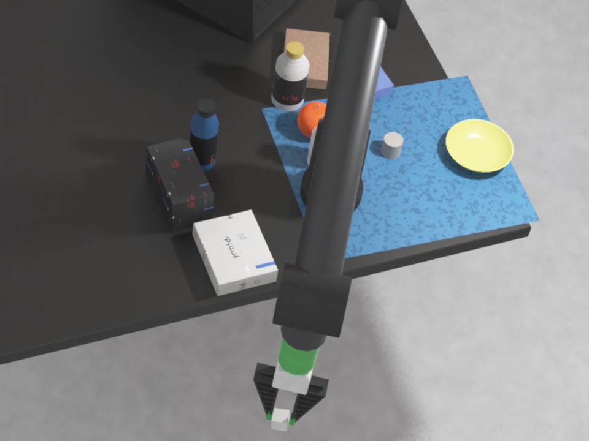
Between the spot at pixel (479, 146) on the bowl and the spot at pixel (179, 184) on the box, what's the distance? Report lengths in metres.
0.56 m.
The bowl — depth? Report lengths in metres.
2.54 m.
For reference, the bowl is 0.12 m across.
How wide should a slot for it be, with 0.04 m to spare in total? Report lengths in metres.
0.16 m.
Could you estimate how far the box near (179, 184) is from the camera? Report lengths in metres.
2.37 m.
